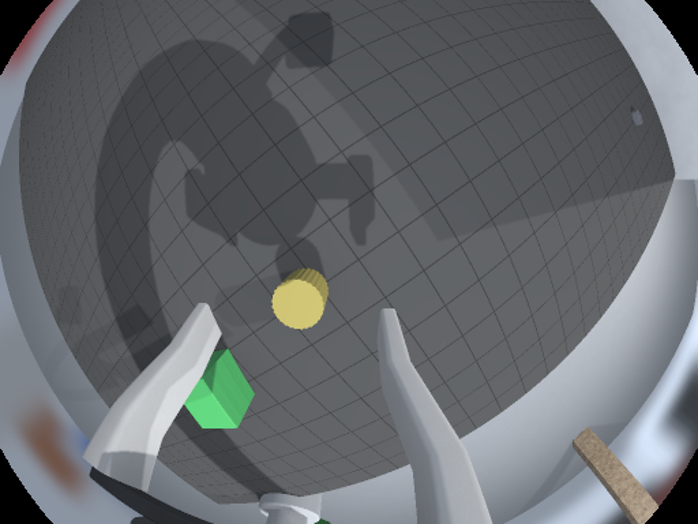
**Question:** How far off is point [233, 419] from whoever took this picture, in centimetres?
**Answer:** 14.1

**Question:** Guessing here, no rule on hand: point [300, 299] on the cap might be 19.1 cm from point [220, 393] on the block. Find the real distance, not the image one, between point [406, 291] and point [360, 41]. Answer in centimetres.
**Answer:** 19.1

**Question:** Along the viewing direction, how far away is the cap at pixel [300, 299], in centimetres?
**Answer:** 13.5

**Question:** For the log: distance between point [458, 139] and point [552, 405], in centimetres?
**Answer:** 184.5

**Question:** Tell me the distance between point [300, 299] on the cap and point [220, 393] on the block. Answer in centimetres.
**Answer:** 9.8

